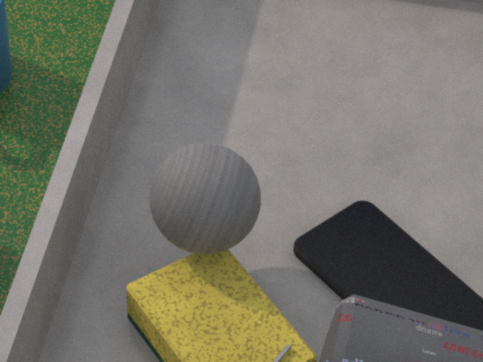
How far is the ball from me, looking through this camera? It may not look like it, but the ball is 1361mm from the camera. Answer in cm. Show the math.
Distance: about 136.1 cm (given)
Answer: 136.1 cm
